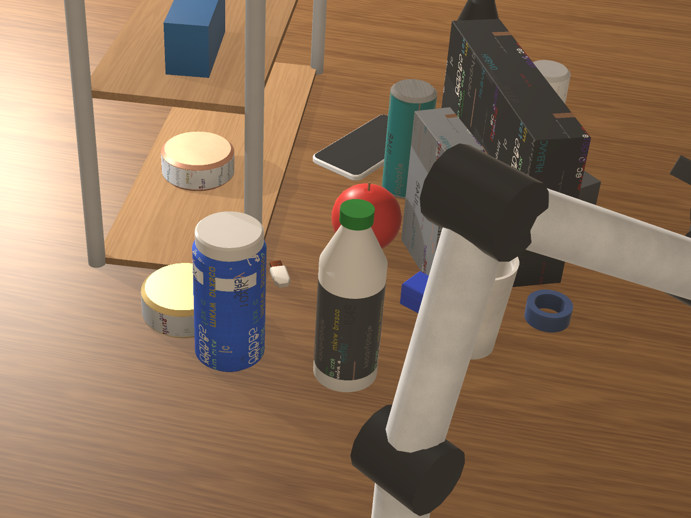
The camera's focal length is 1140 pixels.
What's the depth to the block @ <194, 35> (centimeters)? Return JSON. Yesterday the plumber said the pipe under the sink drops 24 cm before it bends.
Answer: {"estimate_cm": 110.1}
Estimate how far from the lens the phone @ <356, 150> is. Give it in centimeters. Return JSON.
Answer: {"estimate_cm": 141.8}
